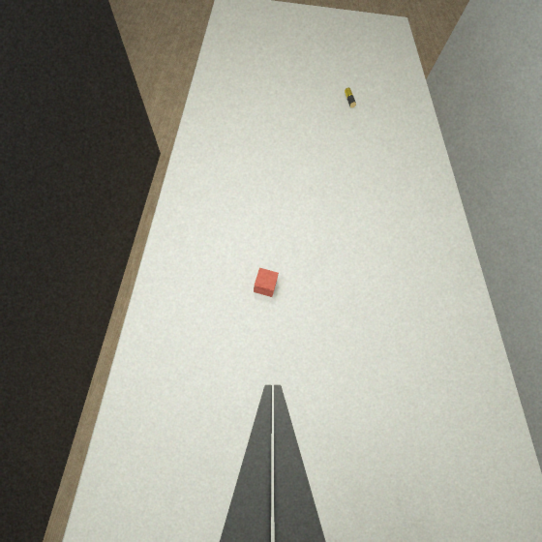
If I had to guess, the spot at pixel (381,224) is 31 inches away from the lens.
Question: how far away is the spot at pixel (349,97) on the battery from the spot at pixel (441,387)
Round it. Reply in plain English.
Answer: The spot at pixel (349,97) on the battery and the spot at pixel (441,387) are 23 inches apart.

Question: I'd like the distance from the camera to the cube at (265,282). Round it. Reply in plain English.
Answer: The depth at the cube at (265,282) is 16 inches.

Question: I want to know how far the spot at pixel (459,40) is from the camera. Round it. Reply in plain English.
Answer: The spot at pixel (459,40) sits 32 inches from the camera.

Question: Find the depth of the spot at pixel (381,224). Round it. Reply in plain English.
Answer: The z-distance from the camera to the spot at pixel (381,224) is 20 inches.

